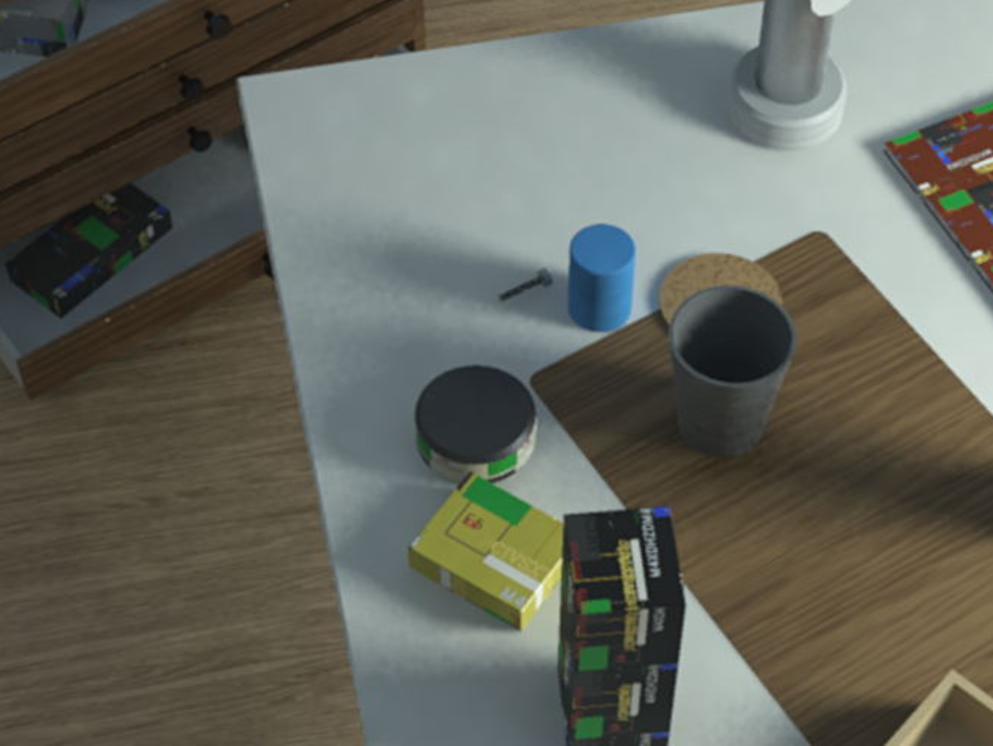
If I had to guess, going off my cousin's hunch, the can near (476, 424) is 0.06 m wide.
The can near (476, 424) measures 0.08 m across.
